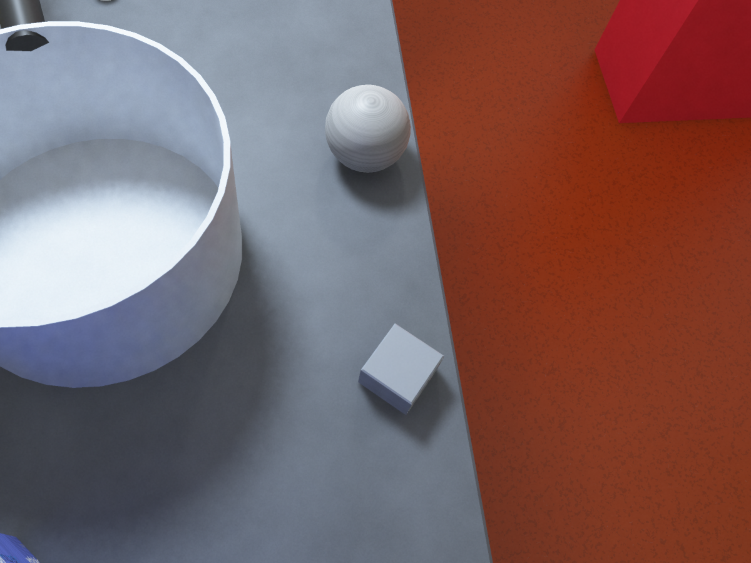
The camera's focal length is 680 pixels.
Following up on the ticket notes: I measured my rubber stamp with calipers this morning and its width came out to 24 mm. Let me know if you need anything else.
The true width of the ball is 51 mm.
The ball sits 398 mm from the camera.
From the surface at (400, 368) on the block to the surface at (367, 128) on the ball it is 142 mm.
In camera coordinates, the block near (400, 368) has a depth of 363 mm.
